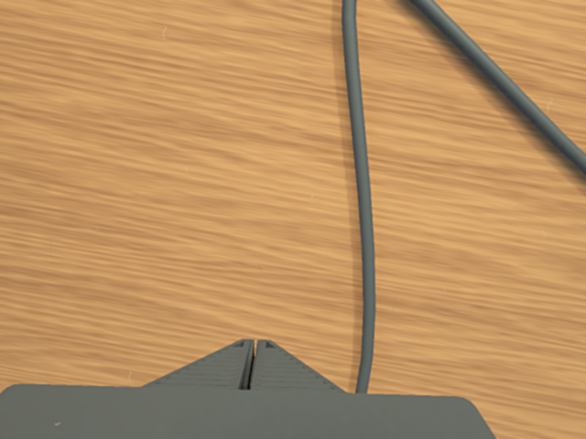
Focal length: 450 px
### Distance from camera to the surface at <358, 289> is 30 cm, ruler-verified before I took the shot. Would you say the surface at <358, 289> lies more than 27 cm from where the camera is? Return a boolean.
True

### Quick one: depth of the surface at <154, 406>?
That's 12.8 cm.

